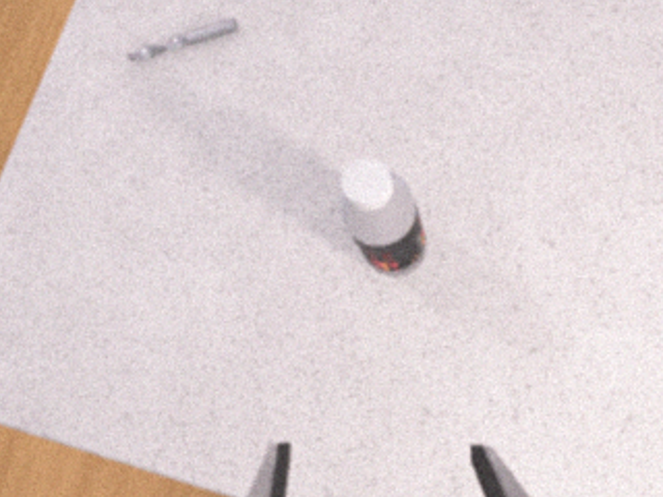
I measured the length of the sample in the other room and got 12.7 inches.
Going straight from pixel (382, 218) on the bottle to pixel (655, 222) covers 8.3 inches.
